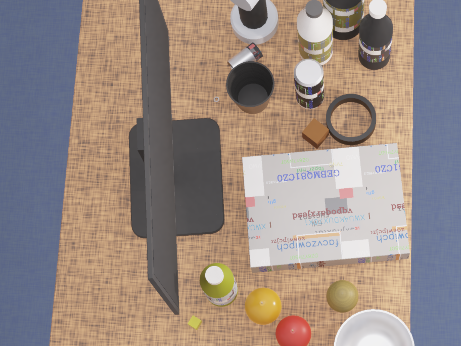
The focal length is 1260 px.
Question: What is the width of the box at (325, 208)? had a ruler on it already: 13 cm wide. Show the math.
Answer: Real size = 13.0 cm, as given
There's nothing to calculate: the width is 13.0 cm.
